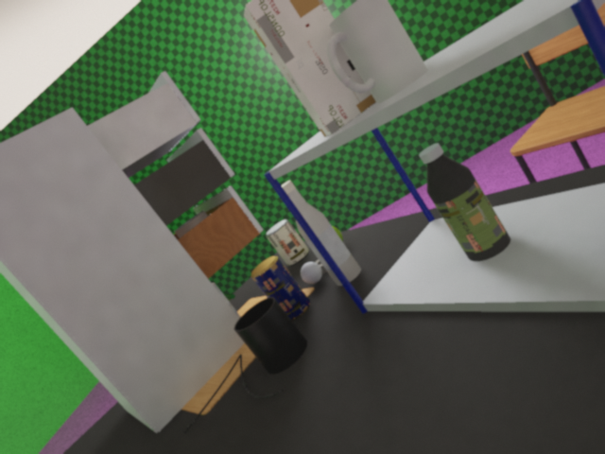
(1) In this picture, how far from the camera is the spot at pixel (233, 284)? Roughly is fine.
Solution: The camera is 439 centimetres from the spot at pixel (233, 284).
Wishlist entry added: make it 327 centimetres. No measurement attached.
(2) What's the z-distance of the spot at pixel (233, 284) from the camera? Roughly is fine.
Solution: About 439 centimetres from the camera.
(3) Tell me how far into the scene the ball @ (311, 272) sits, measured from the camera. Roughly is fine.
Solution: The ball @ (311, 272) sits about 99 centimetres away.
